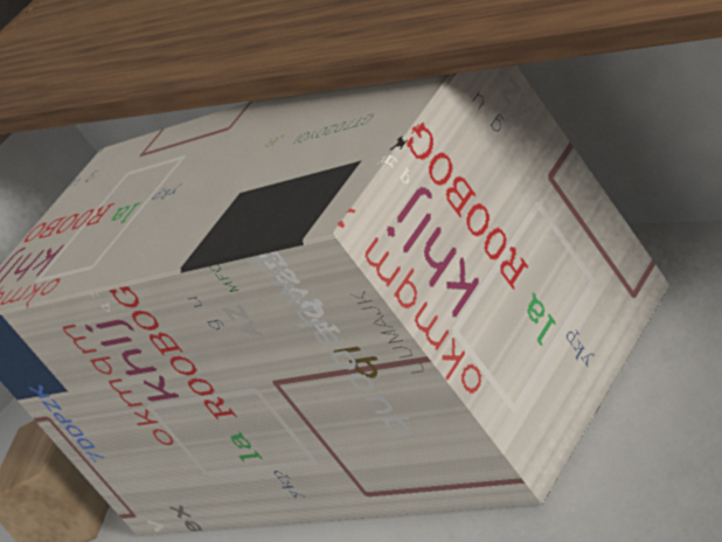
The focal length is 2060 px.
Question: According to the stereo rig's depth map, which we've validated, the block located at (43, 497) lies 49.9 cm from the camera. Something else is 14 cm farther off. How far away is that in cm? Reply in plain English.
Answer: Going by the figure you gave, it's 63.9 cm.

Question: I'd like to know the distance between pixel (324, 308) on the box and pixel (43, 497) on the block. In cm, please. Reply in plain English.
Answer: Pixel (324, 308) on the box and pixel (43, 497) on the block are 14.1 cm apart.

